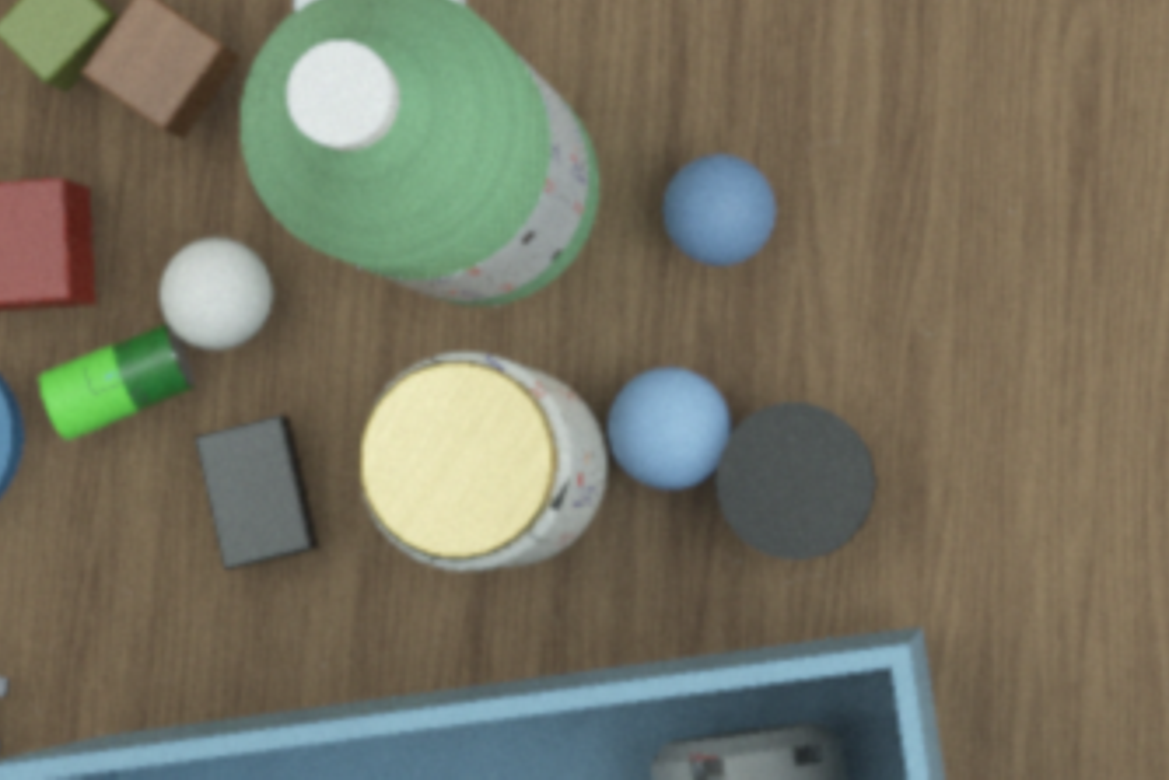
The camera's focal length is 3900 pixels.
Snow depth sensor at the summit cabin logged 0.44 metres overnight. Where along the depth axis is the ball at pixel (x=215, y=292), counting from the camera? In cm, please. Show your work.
Actual size: about 3.8 cm
Edges: (162, 293), (267, 293)
Size in the image = 267 - 162 = 105 px
Distance = focal length * actual size / size in the image = 3900 * 3.8 / 105 = 141.1 cm
